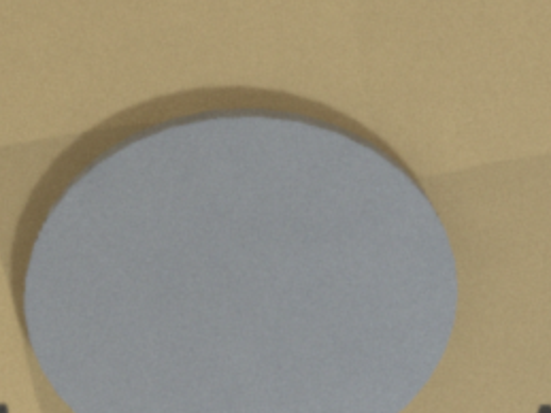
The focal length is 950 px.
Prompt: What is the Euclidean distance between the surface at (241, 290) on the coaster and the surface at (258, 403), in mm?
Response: 30 millimeters

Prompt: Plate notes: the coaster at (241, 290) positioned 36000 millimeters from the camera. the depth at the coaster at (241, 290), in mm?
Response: That 36000 millimeters doesn't fit this picture. I'd estimate 192 millimeters.

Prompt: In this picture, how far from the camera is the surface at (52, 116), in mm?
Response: 175 millimeters

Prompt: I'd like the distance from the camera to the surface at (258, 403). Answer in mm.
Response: 207 millimeters

